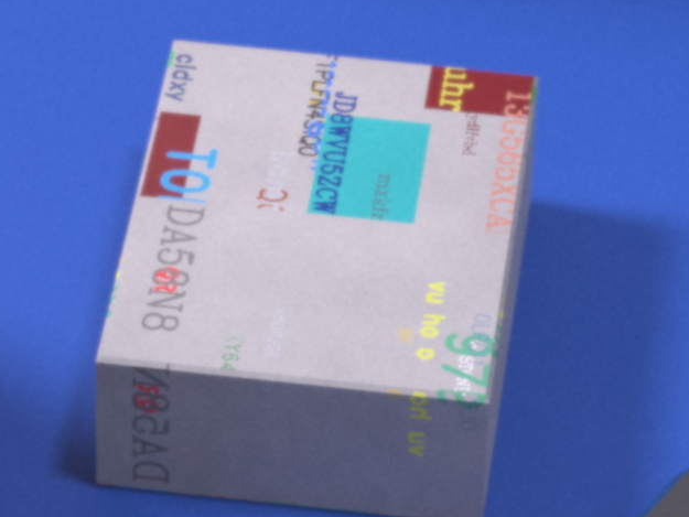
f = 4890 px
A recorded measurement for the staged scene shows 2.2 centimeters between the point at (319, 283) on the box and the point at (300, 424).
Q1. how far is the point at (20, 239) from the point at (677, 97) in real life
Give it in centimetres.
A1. 10.7

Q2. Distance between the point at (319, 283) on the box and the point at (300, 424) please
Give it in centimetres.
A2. 2.2

